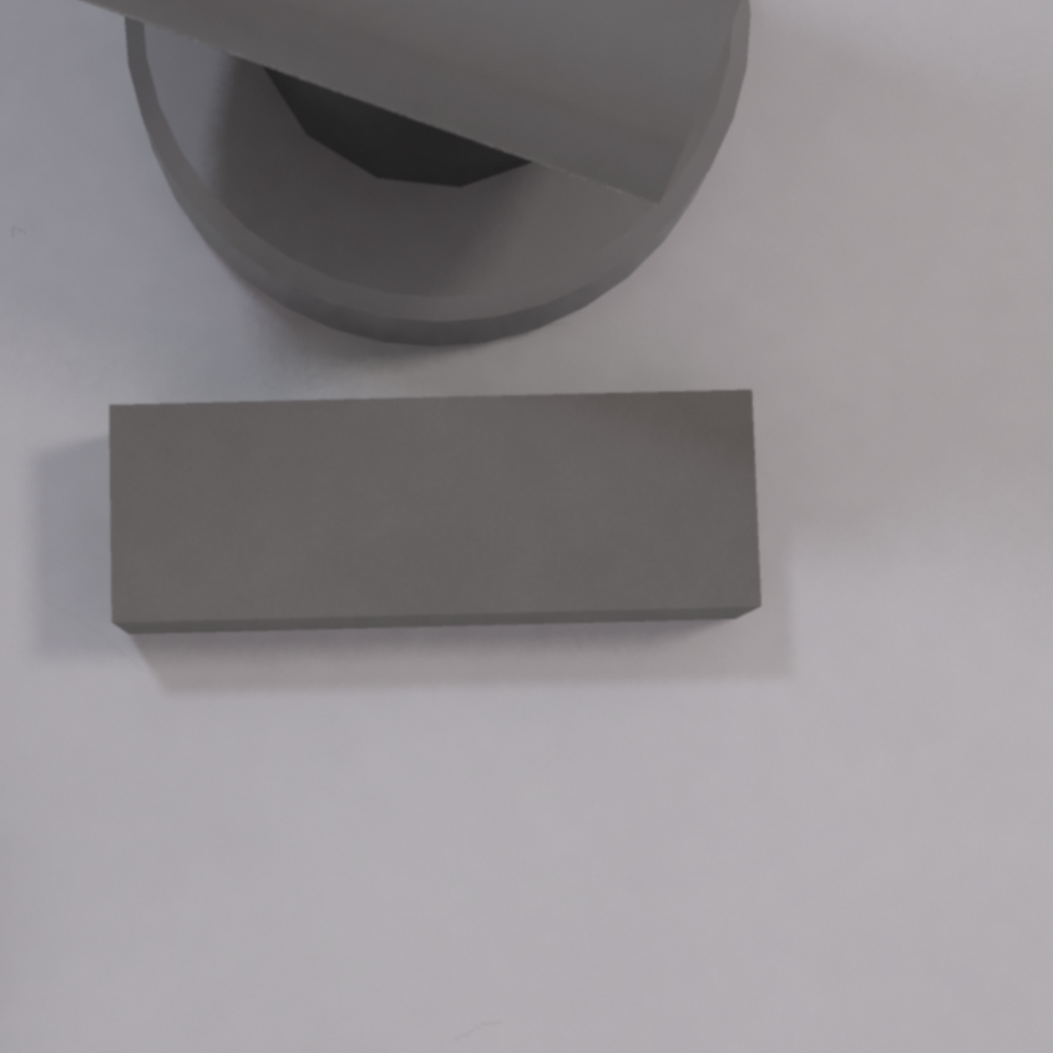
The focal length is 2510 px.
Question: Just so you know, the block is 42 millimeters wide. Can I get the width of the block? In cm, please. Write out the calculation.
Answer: Physical span ≈ 4.2 cm (given)
There's nothing to calculate: the width is 4.2 cm.
